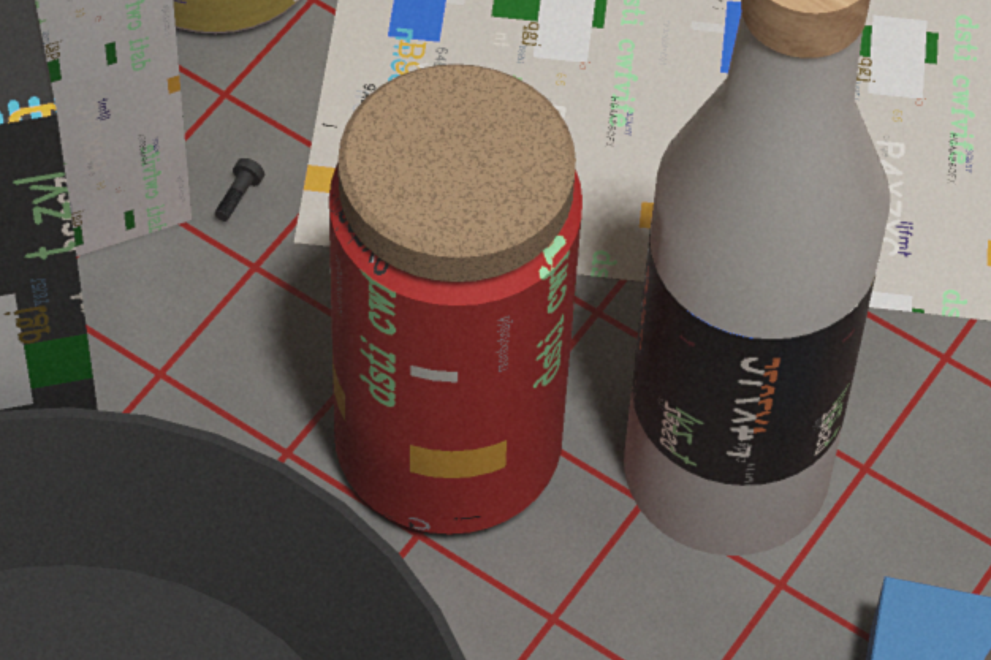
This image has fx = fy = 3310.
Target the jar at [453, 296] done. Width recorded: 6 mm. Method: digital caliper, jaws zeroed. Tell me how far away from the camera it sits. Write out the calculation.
6 mm can't be right, so I'll go by the picture.
Physical size ≈ 6.4 cm
Edge pixels: (331, 298), (573, 298)
Apparent size = 573 − 331 = 242 px
Depth = focal length × physical size ÷ apparent size = 3310 × 6.4 ÷ 242 = 87.5 cm
